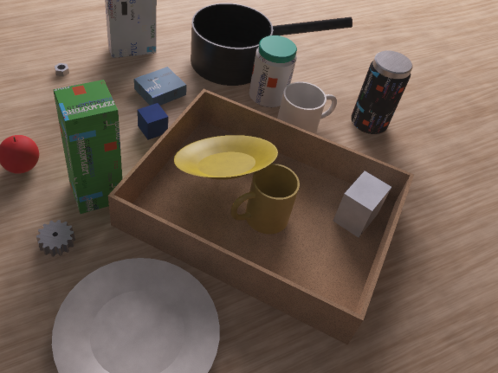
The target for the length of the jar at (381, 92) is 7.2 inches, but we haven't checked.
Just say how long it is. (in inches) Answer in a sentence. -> I'd say 6.4 inches.
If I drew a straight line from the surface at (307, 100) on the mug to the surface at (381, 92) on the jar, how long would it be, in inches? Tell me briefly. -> Looks like 5.5 inches.
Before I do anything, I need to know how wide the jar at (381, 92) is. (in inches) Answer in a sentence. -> That'd be about 2.9 inches.
